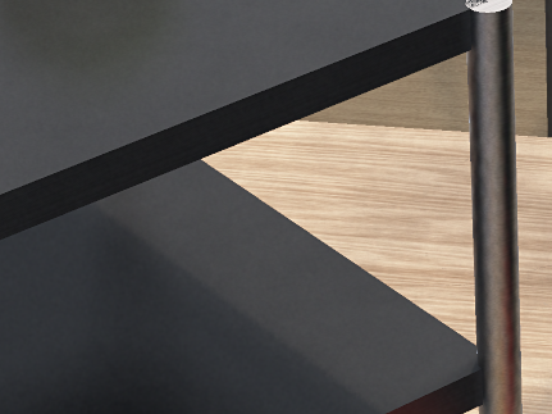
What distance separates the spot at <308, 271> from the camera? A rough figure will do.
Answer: 107 centimeters
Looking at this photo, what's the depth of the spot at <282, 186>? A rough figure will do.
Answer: 141 centimeters
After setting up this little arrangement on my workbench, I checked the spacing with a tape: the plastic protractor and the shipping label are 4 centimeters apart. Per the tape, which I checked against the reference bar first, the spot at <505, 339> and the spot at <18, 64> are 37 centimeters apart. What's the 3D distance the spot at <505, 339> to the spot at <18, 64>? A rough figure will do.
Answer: 37 centimeters
